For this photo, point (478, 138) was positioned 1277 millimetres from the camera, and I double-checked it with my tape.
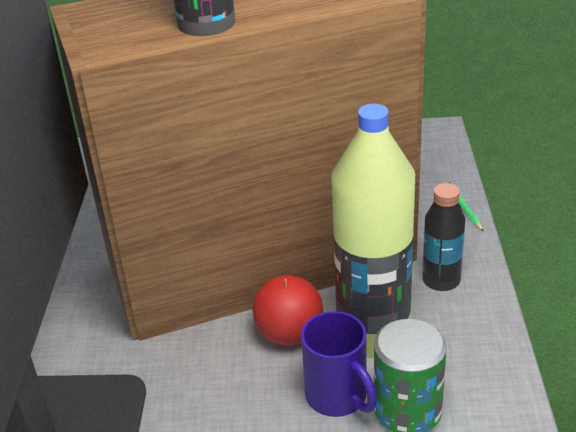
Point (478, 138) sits 1277 millimetres from the camera.
